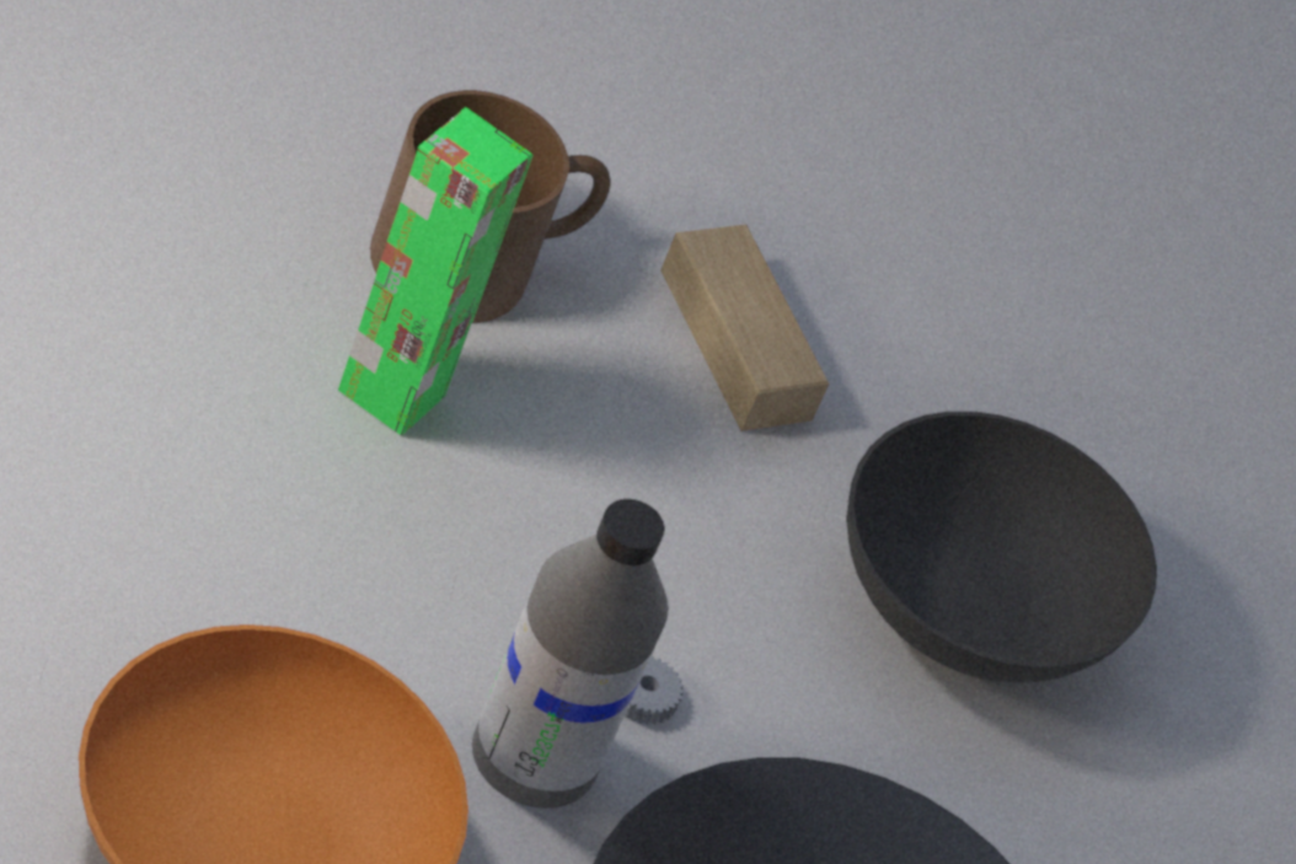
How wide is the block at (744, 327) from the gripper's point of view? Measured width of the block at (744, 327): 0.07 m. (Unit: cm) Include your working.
Real size = 7.0 cm (as stated)
No estimate is needed, so the answer is 7.0 cm.
